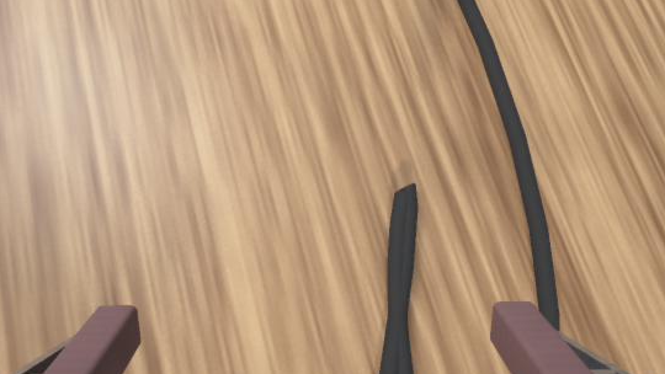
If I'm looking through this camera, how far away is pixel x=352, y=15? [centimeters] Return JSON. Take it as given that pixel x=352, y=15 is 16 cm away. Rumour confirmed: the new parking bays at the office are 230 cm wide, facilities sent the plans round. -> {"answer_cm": 16}
